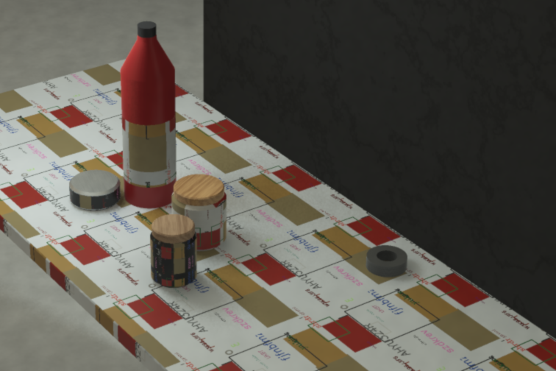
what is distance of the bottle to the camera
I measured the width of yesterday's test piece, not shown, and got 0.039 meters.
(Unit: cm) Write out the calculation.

True size ≈ 31.7 cm
Opposite edges: (146, 21), (150, 207)
Apparent size = √((150 − 146)² + (207 − 21)²) = 186 px
Focal length ≈ 1550 px
Distance = focal length × true size ÷ apparent size = 1550 × 31.7 ÷ 186 = 264.2 cm
